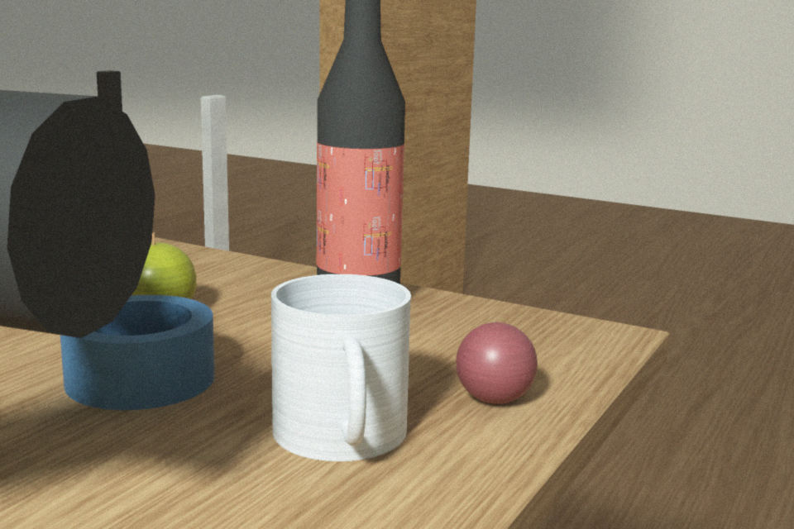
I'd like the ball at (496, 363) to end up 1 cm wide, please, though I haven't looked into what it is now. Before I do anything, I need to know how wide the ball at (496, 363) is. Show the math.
Distance from the camera ≈ 64.7 cm
Edges: (456, 363), (537, 363)
Size in the image = 537 - 456 = 81 px
Focal length ≈ 950 px
Real size = distance from the camera * size in the image / focal length = 64.7 * 81 / 950 = 5.5 cm
